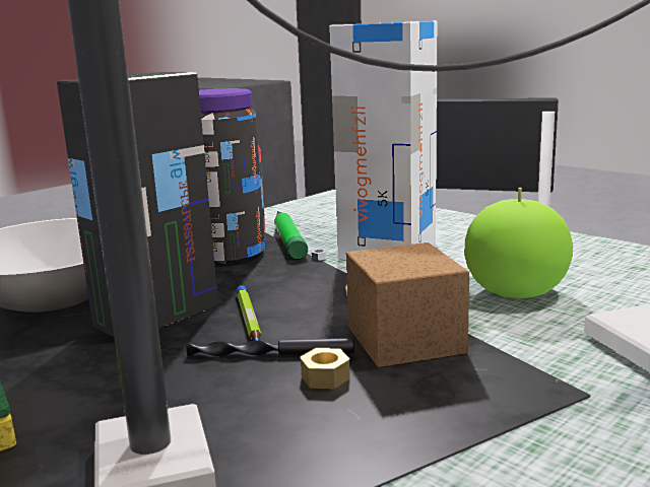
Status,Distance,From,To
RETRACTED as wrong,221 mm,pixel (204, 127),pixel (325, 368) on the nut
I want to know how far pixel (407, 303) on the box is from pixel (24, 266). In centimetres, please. ~36.2 cm
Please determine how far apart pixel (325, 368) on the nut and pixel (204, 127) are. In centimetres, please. They're about 27.4 cm apart.
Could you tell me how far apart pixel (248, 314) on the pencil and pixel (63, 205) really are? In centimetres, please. Approximately 434.4 cm.
